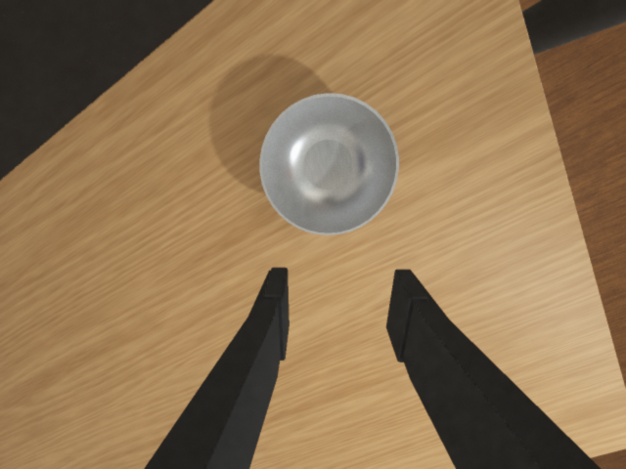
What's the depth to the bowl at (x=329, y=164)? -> 347 mm
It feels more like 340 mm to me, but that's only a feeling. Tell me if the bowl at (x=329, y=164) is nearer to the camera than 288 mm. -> nope
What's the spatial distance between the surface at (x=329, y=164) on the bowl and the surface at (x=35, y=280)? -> 504 mm
